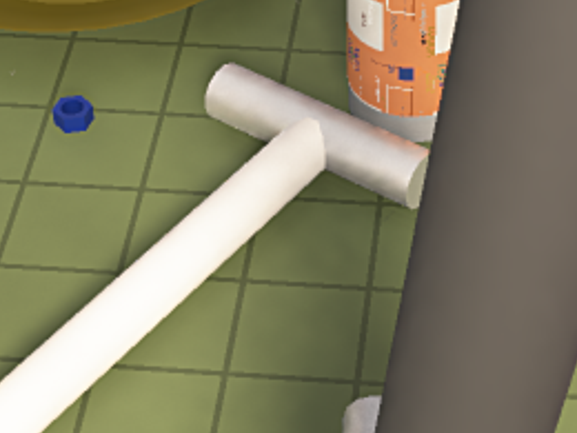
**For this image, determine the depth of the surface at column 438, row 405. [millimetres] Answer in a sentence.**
The surface at column 438, row 405 is at a depth of 403 mm.

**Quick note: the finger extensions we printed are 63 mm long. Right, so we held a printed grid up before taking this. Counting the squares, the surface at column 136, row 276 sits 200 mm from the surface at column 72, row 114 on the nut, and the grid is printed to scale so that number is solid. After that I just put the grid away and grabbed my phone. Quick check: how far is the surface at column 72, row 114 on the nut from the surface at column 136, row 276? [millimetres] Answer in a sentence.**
The surface at column 72, row 114 on the nut and the surface at column 136, row 276 are 200 mm apart.

